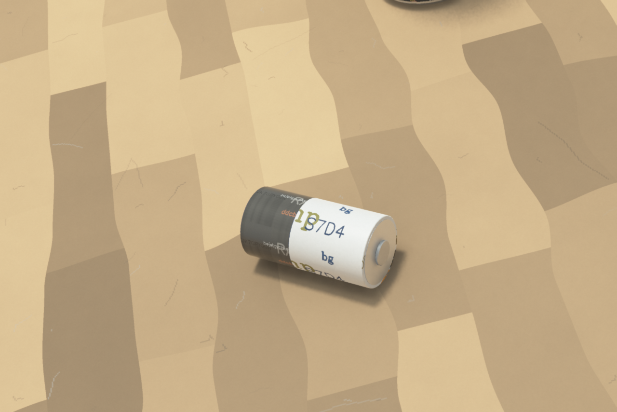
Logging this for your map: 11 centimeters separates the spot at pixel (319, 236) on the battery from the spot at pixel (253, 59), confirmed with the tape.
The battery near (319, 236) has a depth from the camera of 34 centimeters.
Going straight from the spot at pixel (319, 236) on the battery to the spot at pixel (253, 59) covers 11 centimeters.
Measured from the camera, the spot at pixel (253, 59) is 43 centimeters away.
